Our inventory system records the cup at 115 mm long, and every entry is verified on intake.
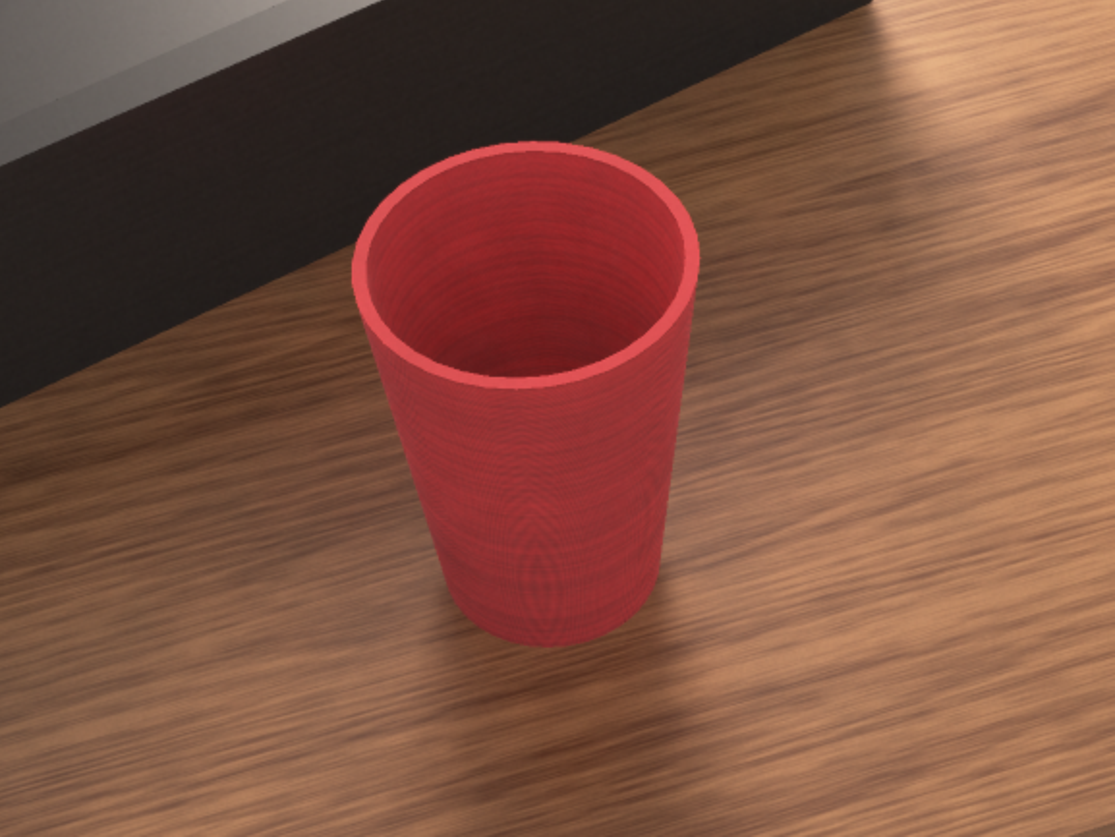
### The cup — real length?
115 mm.

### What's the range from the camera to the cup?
623 mm.

